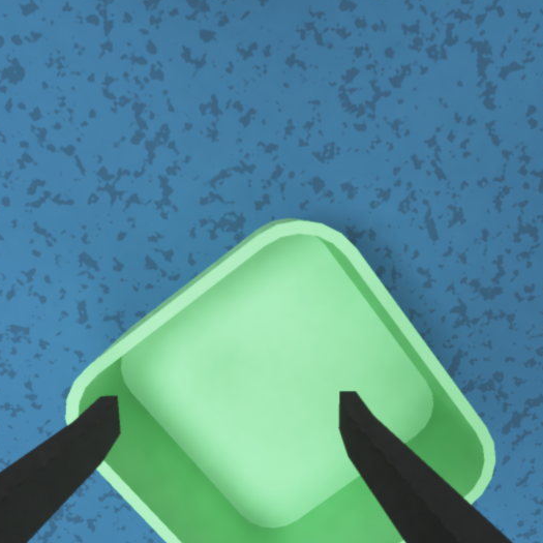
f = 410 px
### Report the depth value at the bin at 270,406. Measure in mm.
around 215 mm

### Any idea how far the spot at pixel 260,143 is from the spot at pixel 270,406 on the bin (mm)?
around 134 mm

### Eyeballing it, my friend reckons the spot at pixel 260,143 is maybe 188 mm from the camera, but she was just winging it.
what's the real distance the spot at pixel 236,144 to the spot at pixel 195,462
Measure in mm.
around 167 mm

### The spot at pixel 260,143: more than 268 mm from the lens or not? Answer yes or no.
no

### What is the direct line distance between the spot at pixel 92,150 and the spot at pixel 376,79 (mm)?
around 139 mm

